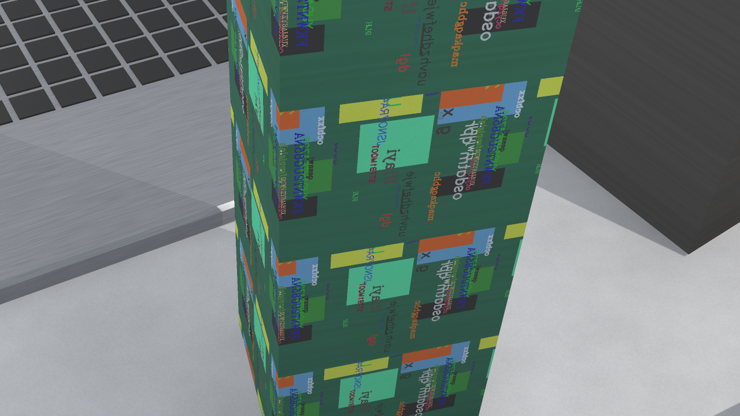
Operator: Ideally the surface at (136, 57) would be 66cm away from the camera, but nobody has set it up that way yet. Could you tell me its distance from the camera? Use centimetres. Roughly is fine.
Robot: 48cm.
